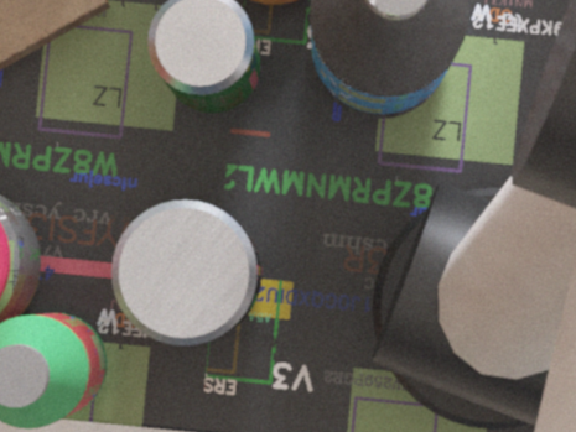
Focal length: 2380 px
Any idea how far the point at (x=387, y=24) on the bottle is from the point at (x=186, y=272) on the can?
21.2 cm
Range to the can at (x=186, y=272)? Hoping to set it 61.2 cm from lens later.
120.9 cm
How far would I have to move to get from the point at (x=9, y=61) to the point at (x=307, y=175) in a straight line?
17.6 cm
